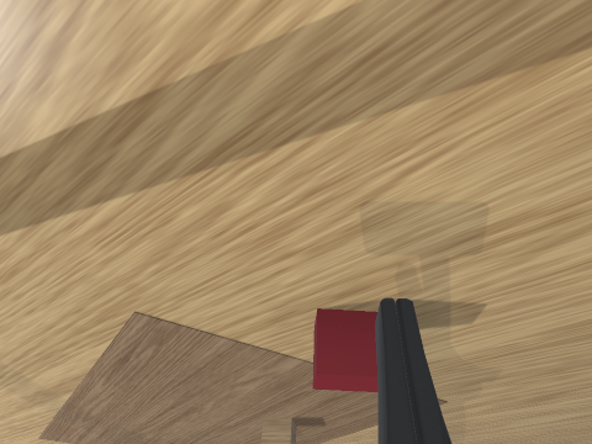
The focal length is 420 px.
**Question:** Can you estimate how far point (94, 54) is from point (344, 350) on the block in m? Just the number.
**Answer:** 0.237

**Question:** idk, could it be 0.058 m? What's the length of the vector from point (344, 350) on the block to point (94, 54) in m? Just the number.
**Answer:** 0.237

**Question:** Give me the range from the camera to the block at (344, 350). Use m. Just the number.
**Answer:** 0.303

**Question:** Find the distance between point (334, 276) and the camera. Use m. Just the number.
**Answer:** 0.289

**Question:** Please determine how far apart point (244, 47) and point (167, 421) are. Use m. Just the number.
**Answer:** 0.557

